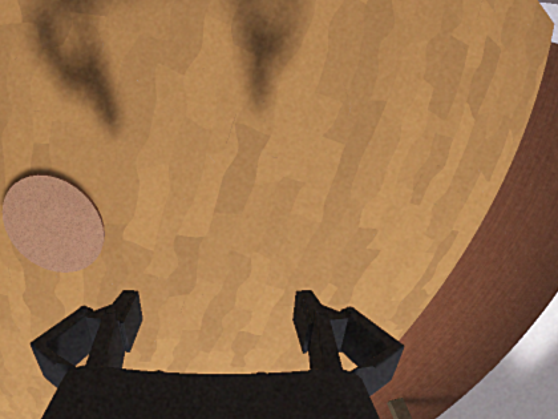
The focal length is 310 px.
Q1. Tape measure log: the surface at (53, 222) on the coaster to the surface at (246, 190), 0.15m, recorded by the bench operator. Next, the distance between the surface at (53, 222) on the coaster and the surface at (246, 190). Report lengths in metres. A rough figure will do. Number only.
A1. 0.15

